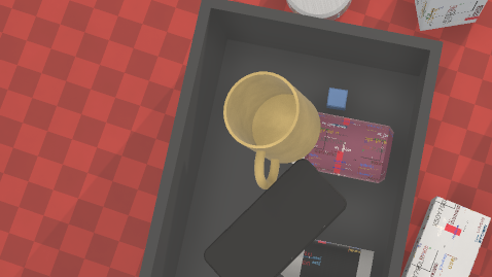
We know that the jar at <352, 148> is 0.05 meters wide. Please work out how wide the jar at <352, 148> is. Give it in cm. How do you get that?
Physical size = 5.0 cm (given)
Answer: 5.0 cm
